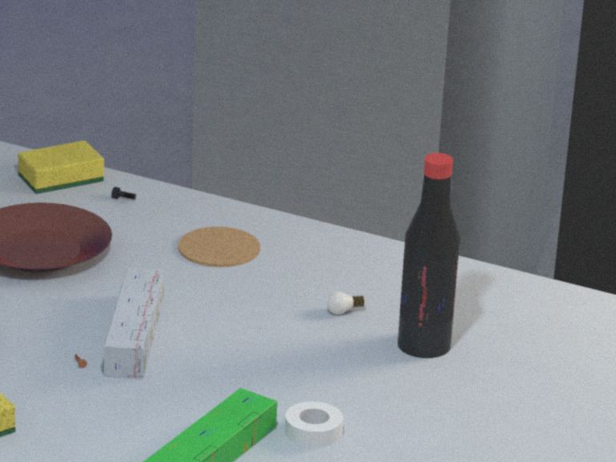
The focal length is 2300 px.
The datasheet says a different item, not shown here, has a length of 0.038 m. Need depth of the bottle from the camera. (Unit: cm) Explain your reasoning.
Physical span ≈ 23.7 cm
Endpoints: (423, 358), (439, 153)
Apparent span = √((439 − 423)² + (358 − 153)²) = 206 px
Depth = focal length × physical span ÷ apparent span = 2300 × 23.7 ÷ 206 = 264.6 cm
